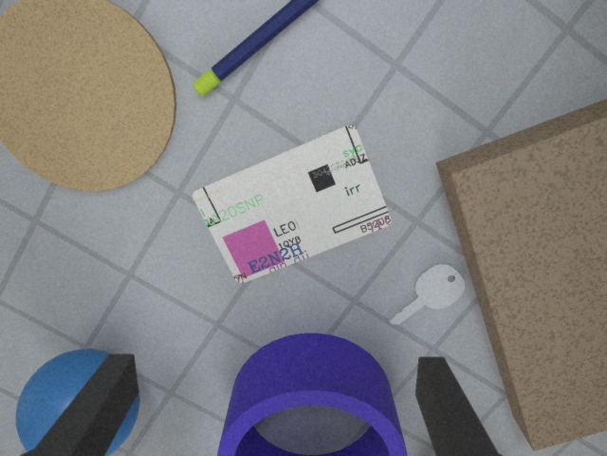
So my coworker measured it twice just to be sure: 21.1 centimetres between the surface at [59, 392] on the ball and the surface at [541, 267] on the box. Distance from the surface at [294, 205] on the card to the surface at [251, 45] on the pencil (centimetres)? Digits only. 7.1
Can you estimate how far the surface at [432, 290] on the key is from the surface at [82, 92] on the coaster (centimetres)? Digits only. 18.1
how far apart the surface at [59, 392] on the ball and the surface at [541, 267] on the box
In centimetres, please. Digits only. 21.1
